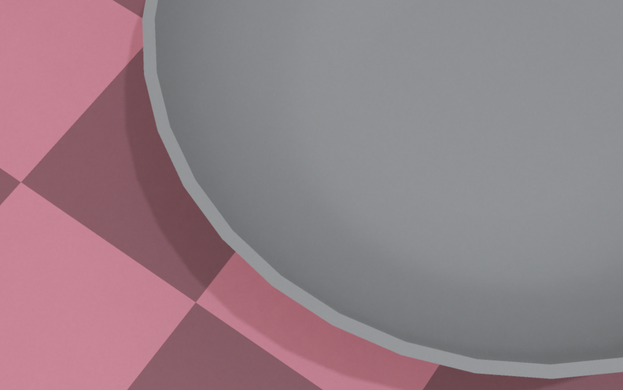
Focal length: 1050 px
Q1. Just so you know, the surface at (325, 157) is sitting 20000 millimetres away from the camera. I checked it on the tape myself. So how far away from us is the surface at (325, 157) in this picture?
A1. It looks closer to 279 millimetres, so I'd double-check that 20000 millimetres.

